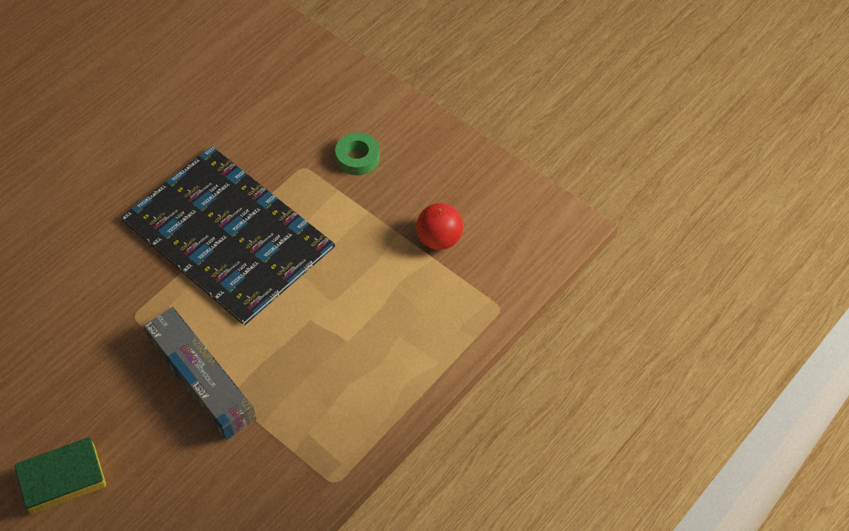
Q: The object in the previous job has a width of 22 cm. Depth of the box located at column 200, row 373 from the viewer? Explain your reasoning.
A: Physical size ~ 4.8 cm
Opposite edges: (184, 384), (216, 359)
Size in the image = sqrt((216 - 184)**2 + (384 - 359)**2) = 41 px
Focal length ~ 1210 px
Depth = focal length * physical size / size in the image = 1210 * 4.8 / 41 = 141.7 cm
